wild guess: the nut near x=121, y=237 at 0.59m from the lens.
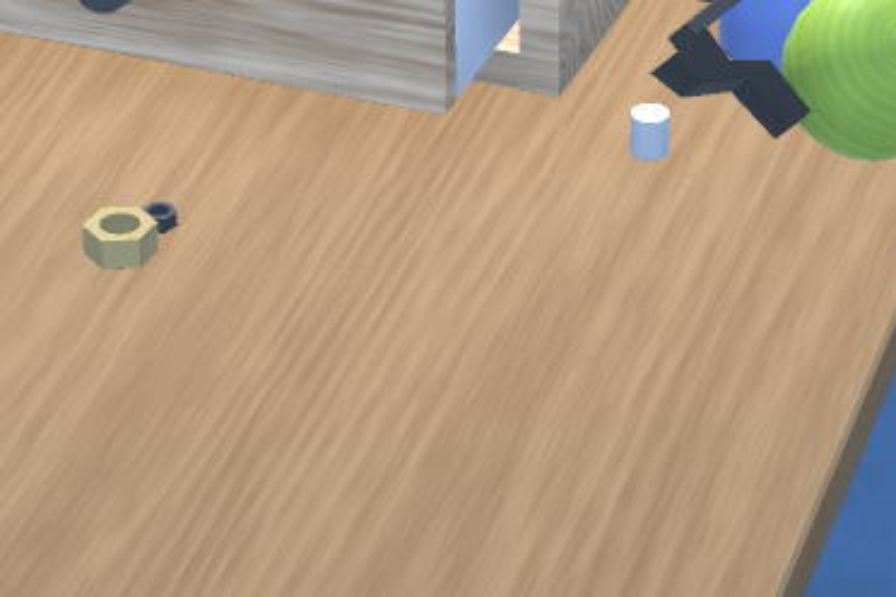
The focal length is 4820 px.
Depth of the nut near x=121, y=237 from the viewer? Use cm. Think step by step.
Physical size ~ 2.9 cm
Edge pixels: (83, 238), (157, 238)
Size in the image = 157 - 83 = 74 px
Depth = focal length * physical size / size in the image = 4820 * 2.9 / 74 = 188.9 cm
